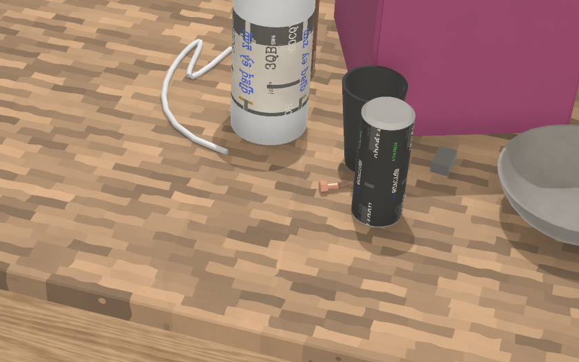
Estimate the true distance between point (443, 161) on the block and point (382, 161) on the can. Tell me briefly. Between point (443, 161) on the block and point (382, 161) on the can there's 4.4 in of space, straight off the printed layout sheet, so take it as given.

Straight line: 4.4 in.

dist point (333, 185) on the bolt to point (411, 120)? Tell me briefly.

It comes to 4.2 in.

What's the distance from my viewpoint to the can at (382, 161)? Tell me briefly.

The camera is 34.4 in from the can at (382, 161).

